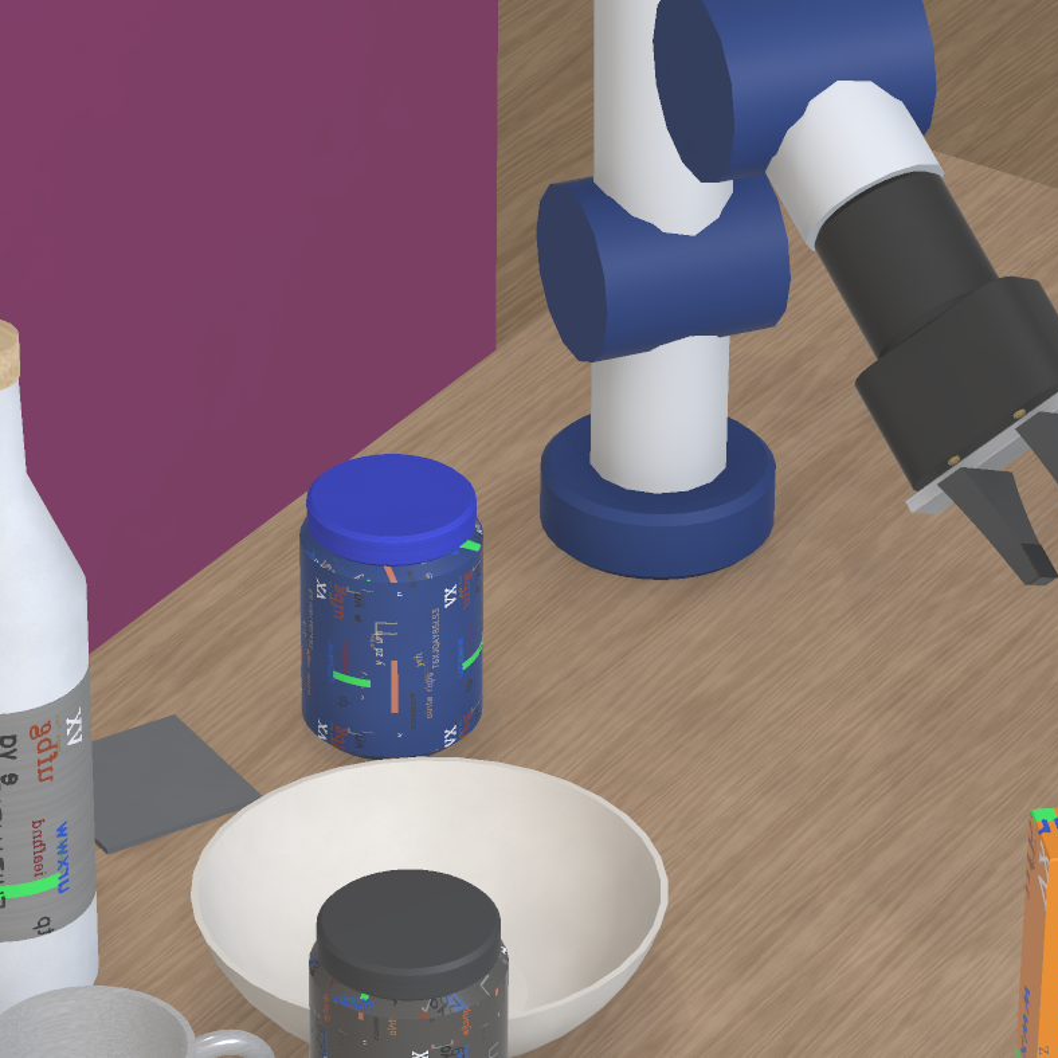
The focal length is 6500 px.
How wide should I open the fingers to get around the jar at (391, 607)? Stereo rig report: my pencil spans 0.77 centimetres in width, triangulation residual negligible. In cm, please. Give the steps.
Depth: about 280.3 cm
Endpoints: (301, 606), (482, 606)
Apparent size = 482 - 301 = 181 px
Physical size = depth * apparent size / focal length = 280.3 * 181 / 6500 = 7.8 cm
